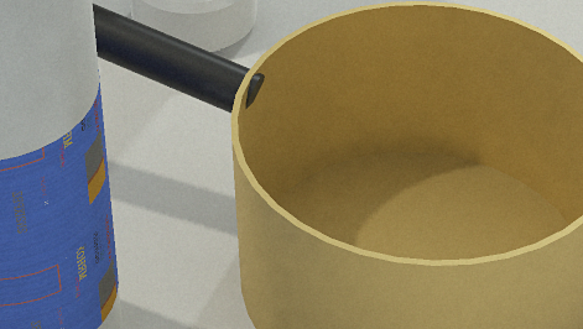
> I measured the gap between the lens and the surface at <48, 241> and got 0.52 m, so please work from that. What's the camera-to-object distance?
0.52 m
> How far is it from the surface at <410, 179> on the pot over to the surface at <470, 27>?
0.067 m
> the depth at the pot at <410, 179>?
0.654 m
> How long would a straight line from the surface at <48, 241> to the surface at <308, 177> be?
0.158 m
